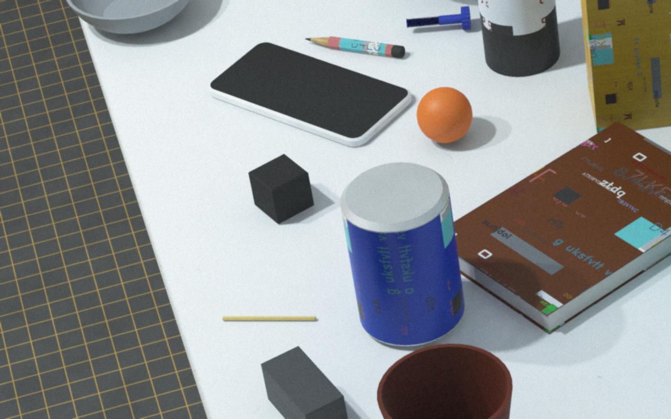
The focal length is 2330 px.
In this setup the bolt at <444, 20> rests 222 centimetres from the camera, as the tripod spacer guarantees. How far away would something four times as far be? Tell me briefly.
Going by the figure you gave, it's 888 centimetres.
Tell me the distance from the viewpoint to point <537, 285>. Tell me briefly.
The distance from the camera to point <537, 285> is 189 centimetres.
